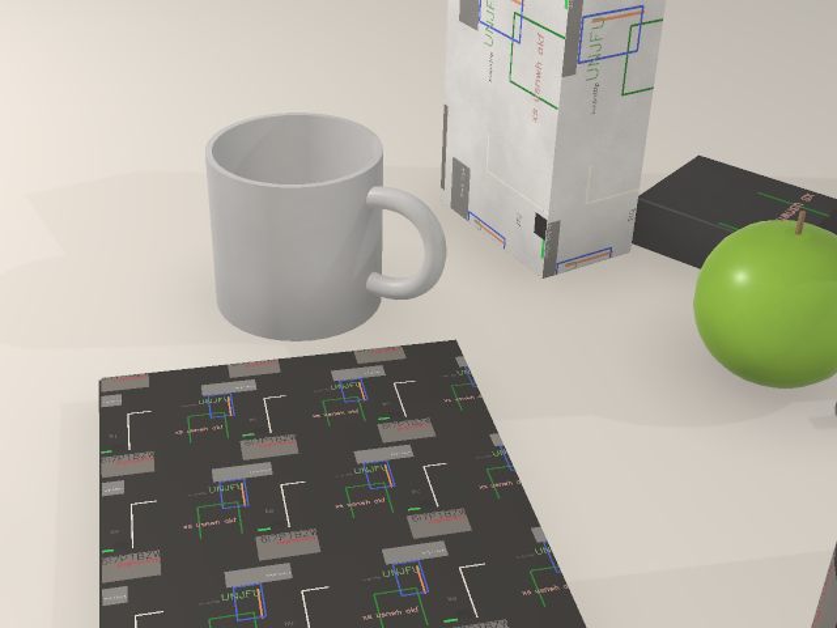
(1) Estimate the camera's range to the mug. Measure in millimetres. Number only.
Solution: 507
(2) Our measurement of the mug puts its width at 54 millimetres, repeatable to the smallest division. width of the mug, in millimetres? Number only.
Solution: 54
